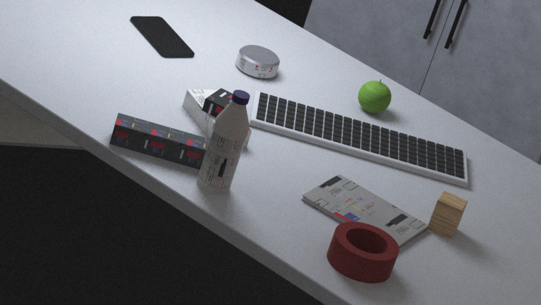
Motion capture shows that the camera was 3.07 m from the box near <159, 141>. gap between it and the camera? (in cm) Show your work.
Depth = 307.0 cm, as given
So the depth is 307.0 cm.
